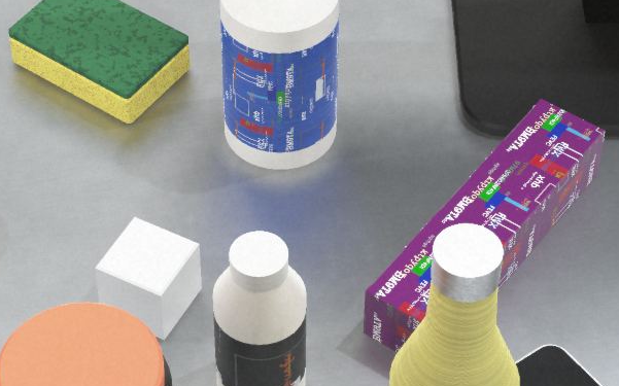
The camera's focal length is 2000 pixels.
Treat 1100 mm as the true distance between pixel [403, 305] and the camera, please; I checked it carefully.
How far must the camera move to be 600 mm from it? That would be 500 mm.
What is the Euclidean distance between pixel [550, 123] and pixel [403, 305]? I get 166 mm.
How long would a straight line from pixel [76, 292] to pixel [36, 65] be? Straight line: 179 mm.
